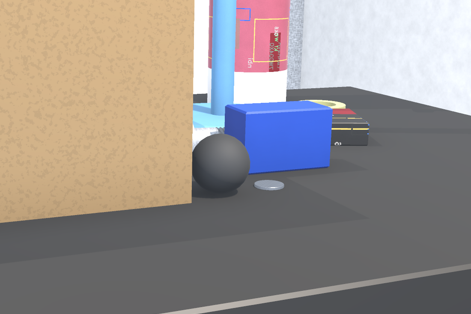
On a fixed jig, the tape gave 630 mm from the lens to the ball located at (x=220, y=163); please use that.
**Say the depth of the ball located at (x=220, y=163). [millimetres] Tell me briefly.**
Depth: 630 mm.

